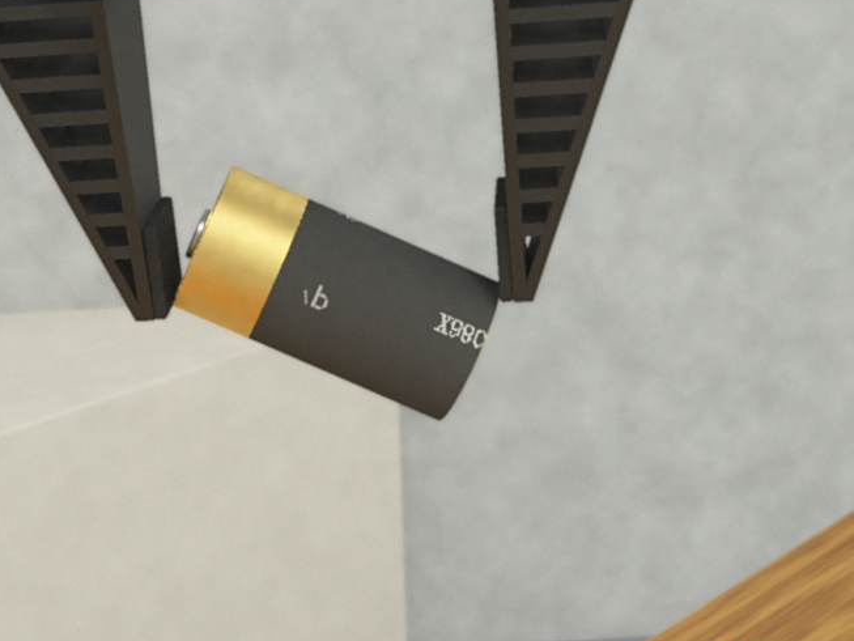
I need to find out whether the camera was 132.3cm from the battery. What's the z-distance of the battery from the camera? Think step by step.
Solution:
Real size ≈ 2.5 cm
Edge pixels: (306, 363), (367, 224)
Size in pixels = √((367 − 306)² + (363 − 224)²) = 152 px
Focal length ≈ 2010 px
Distance from the camera = focal length × real size / size in pixels = 2010 × 2.5 / 152 = 33.1 cm
